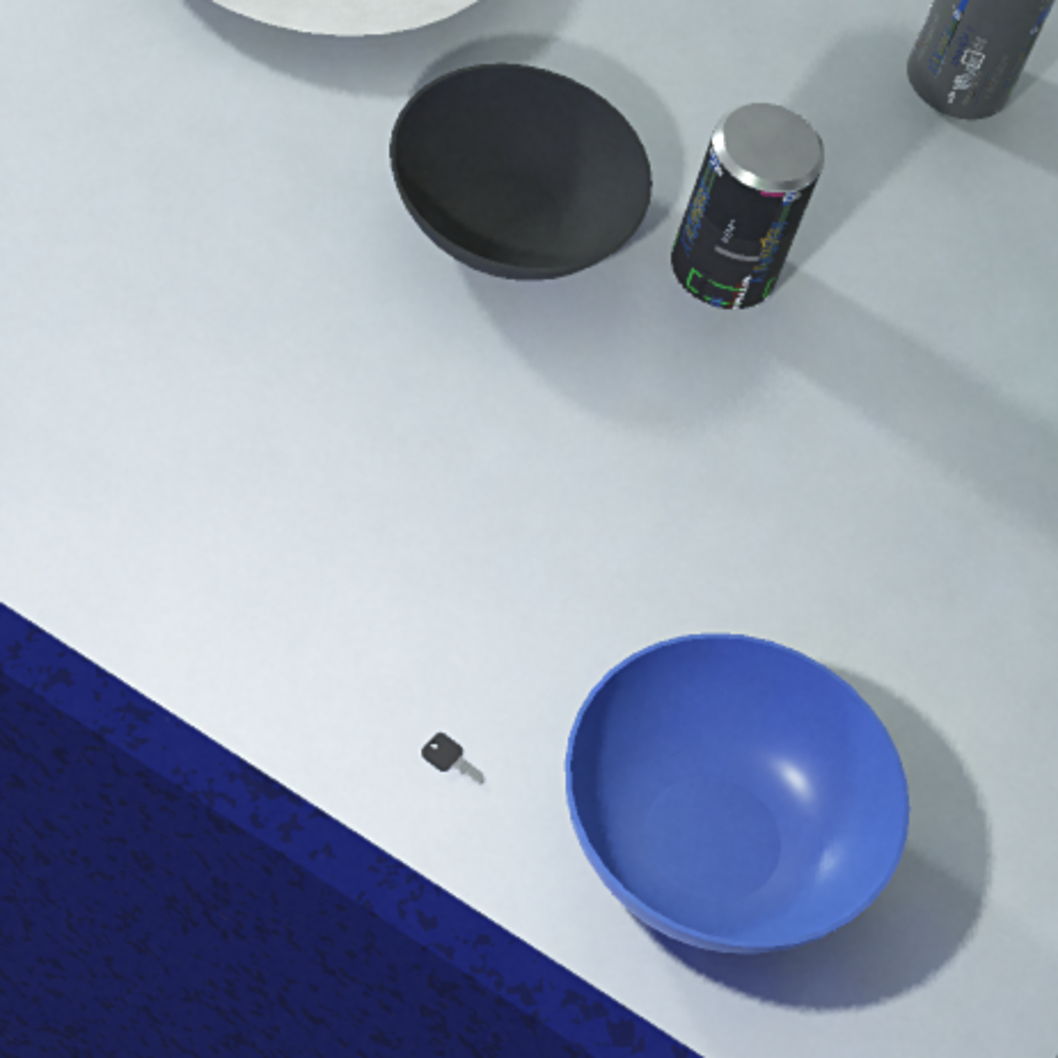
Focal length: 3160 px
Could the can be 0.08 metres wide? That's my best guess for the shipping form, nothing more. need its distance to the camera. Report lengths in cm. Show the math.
Real size ≈ 6.5 cm
Opposite edges: (694, 185), (798, 227)
Size in the image = √((798 − 694)² + (227 − 185)²) = 112 px
Distance from the camera = focal length × real size / size in the image = 3160 × 6.5 / 112 = 183.4 cm
